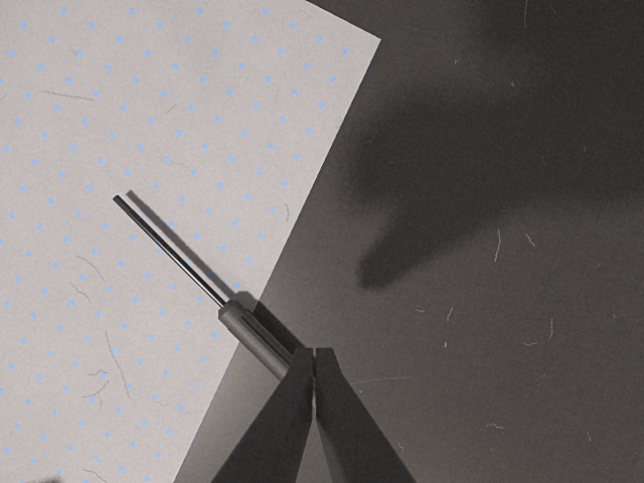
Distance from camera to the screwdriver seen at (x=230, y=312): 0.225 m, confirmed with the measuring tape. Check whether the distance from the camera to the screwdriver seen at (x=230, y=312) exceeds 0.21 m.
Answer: Yes.
